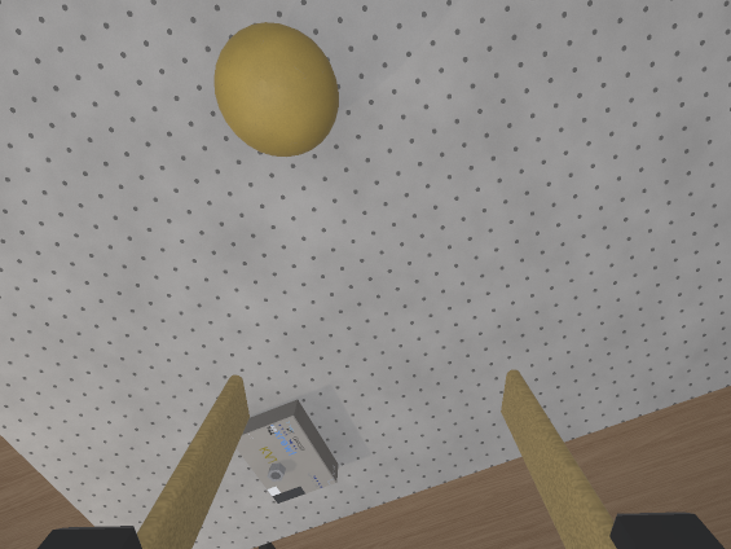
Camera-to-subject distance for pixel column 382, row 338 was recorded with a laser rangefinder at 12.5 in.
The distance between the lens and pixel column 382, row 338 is 12.5 in.
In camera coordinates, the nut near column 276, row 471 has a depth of 13.1 in.
